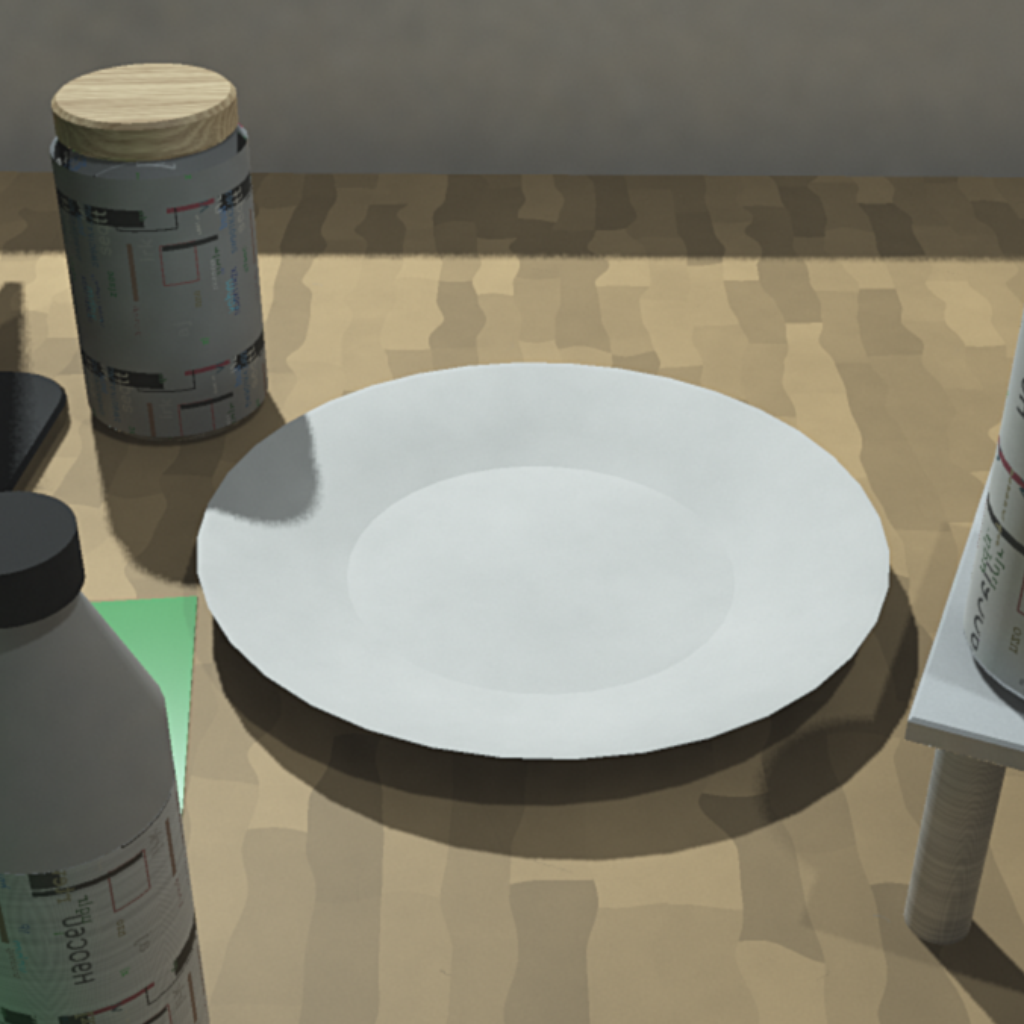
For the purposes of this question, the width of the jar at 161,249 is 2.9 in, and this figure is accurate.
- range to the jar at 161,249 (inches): 25.1
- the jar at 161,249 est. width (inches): 2.9
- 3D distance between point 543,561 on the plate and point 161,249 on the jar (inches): 7.4
